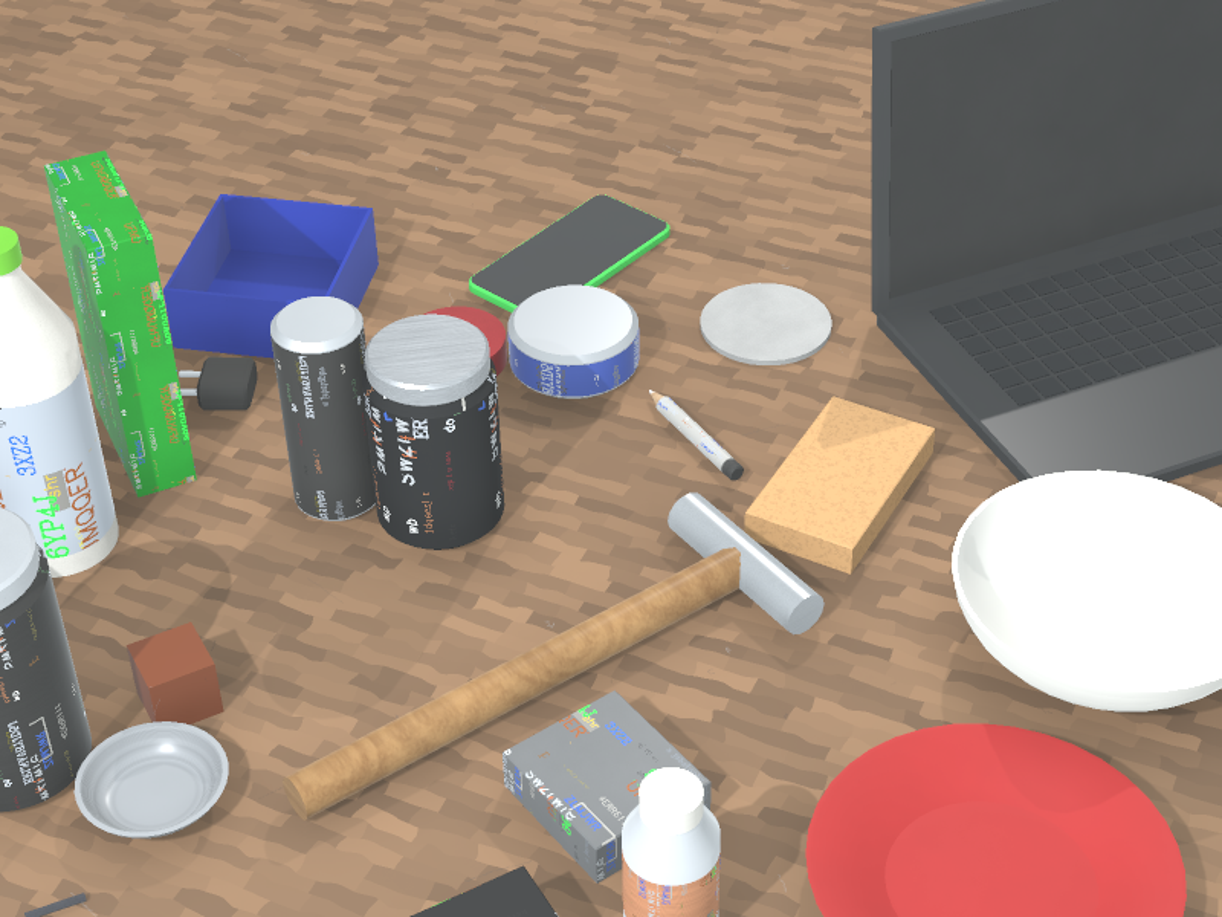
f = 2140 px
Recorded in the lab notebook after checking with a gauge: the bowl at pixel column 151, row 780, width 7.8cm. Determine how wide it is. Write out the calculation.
Actual span = 7.8 cm (as stated)
Answer: 7.8 cm
